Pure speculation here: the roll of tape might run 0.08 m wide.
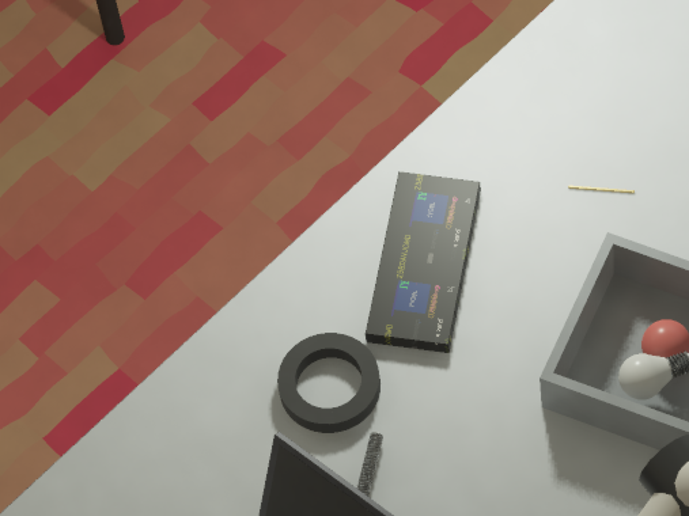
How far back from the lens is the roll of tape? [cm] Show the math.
Actual size: about 11.6 cm
Endpoints: (277, 382), (379, 382)
Size in the image = 379 - 277 = 102 px
Focal length: about 3690 px
Depth = focal length * actual size / size in the image = 3690 * 11.6 / 102 = 419.6 cm
